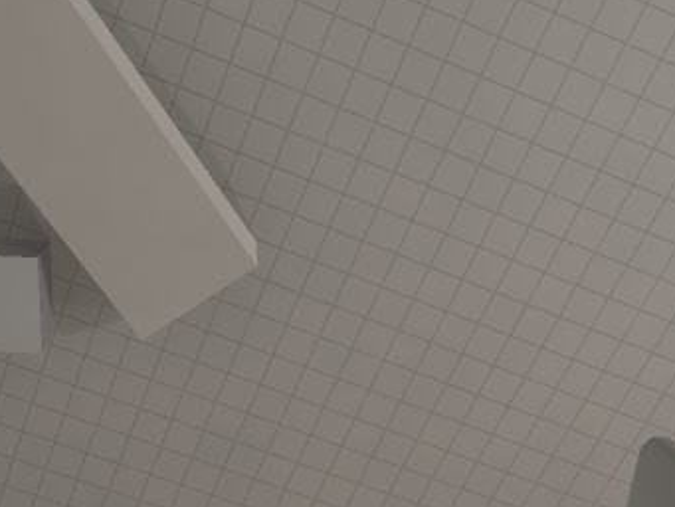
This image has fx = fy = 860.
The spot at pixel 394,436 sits 33.2 cm from the camera.
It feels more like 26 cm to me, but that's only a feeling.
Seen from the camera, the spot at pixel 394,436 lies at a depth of 33.2 cm.
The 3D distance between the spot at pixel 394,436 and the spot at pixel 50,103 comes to 17.5 cm.
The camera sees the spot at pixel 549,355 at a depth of 32.7 cm.
